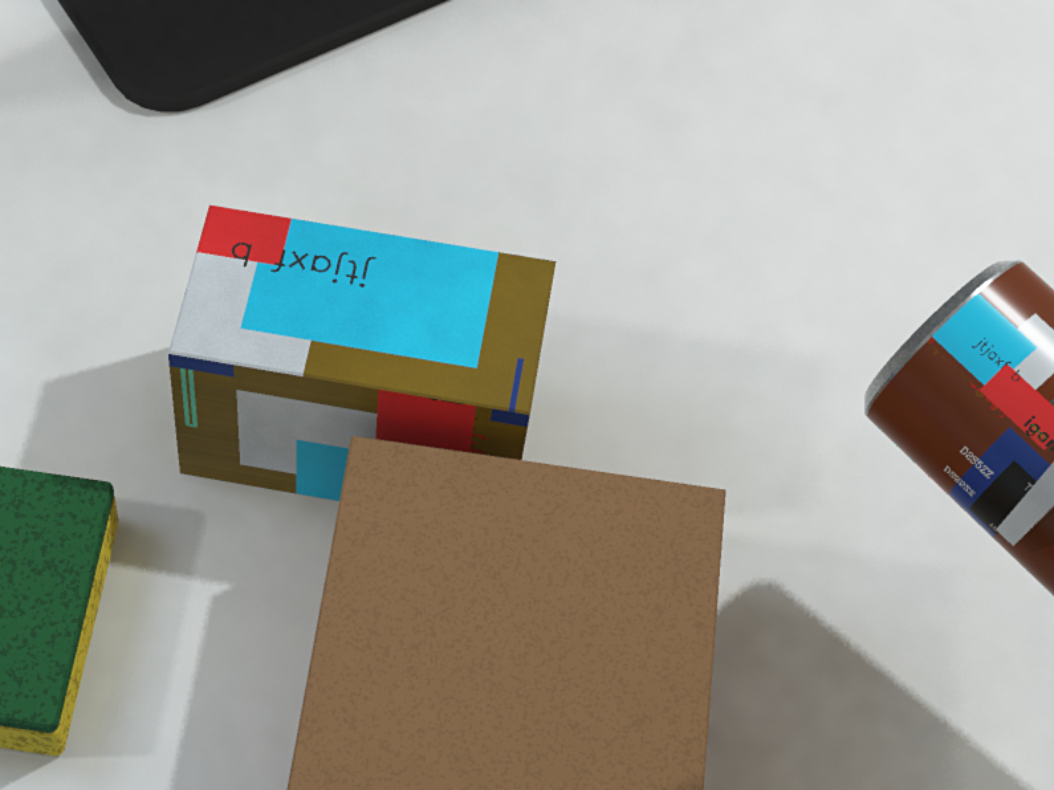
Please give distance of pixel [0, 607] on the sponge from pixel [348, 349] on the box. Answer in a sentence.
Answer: The 3D distance between pixel [0, 607] on the sponge and pixel [348, 349] on the box comes to 146 millimeters.
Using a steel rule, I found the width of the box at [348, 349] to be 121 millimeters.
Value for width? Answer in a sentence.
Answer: The physical width of the box at [348, 349] comes out to 121 millimeters.
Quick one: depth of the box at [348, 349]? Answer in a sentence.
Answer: The box at [348, 349] has a depth from the camera of 687 millimeters.
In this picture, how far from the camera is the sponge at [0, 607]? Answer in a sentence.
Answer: Along the camera's viewing axis, the sponge at [0, 607] is 698 millimeters out.
